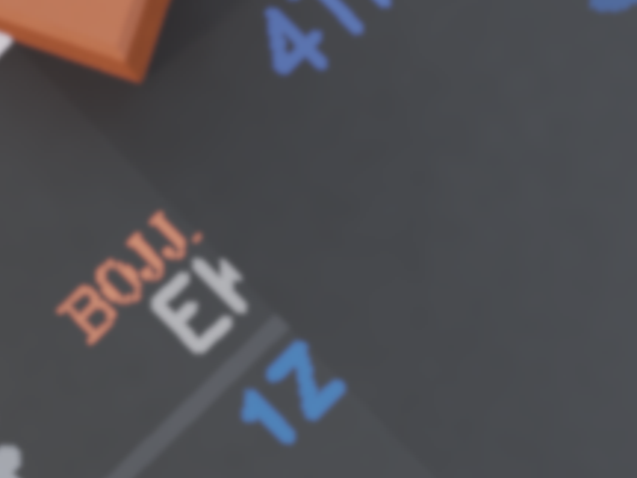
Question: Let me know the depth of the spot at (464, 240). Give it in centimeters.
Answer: ~18 cm.

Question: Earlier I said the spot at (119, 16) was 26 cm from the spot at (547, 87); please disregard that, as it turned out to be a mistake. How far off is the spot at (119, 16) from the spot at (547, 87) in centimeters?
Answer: ~6 cm.

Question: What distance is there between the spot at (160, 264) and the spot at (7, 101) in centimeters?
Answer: ~3 cm.

